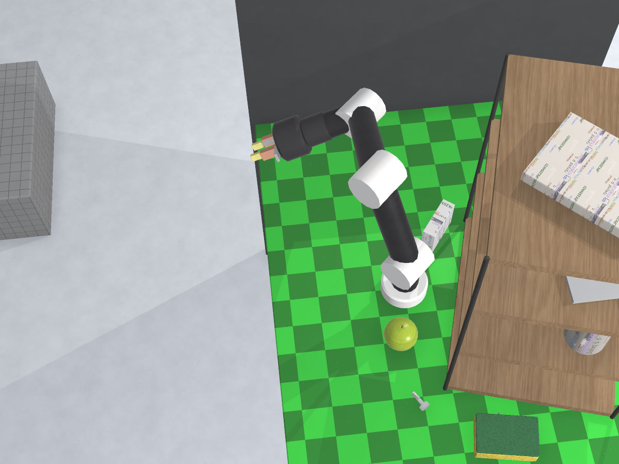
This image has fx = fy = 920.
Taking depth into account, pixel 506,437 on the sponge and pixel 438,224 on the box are 0.4 meters apart.
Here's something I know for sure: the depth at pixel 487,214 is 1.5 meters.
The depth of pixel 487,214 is 1.5 meters.
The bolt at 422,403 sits 1.7 meters from the camera.
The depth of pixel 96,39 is 3 meters.
